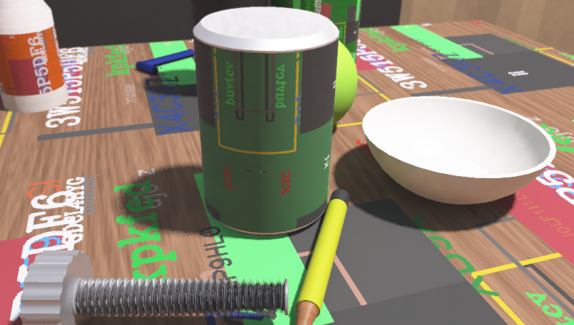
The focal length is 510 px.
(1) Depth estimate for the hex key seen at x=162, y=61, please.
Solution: 0.532 meters.
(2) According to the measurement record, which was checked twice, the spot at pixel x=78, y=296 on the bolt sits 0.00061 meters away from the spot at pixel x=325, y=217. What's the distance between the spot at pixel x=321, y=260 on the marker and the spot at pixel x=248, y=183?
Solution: 0.054 meters.
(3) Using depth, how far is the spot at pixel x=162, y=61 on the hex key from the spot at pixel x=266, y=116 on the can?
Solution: 0.321 meters.
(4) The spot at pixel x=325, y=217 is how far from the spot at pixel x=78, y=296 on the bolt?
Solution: Roughly 0.134 meters. The 0.00061 meters figure must have the wrong number or unit.
